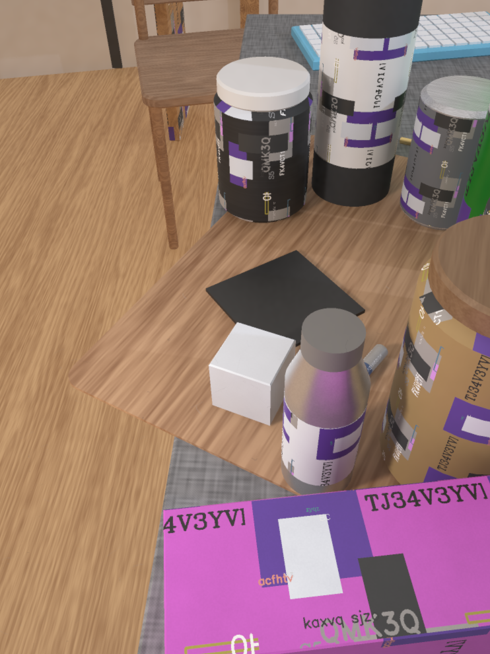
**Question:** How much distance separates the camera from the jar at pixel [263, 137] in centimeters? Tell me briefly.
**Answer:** Depth: 47.8 cm.

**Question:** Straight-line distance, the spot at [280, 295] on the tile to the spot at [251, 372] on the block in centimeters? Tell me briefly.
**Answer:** Estimated: 12.1 cm.

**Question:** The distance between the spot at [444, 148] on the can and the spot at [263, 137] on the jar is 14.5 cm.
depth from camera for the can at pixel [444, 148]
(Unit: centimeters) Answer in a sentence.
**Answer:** The depth is 47.5 cm.

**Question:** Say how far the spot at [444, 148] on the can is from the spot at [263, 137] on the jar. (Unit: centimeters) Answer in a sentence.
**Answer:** I'll go with the given 14.5 cm.

